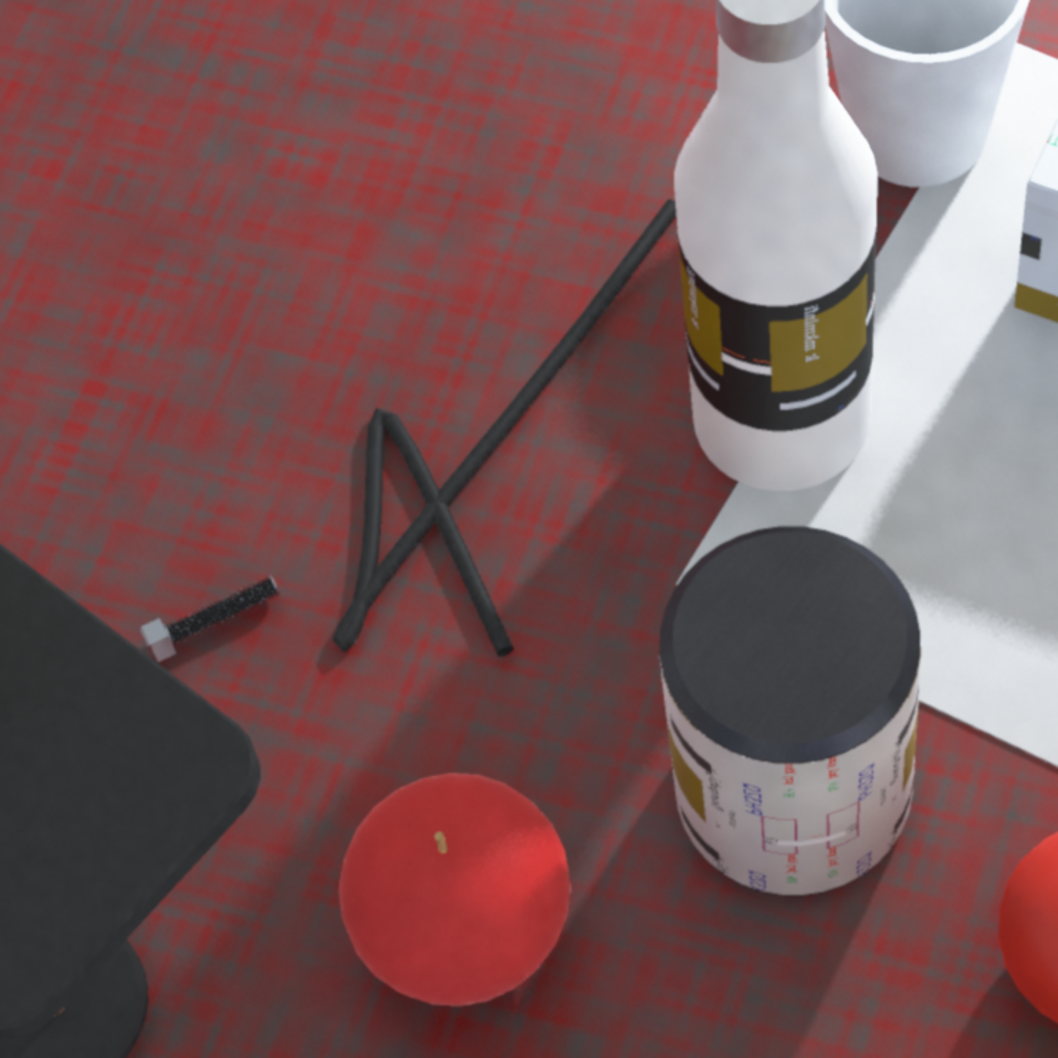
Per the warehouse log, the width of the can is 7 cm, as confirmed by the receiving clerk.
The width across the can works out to 7 cm.
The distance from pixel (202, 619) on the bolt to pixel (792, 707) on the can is 23 cm.
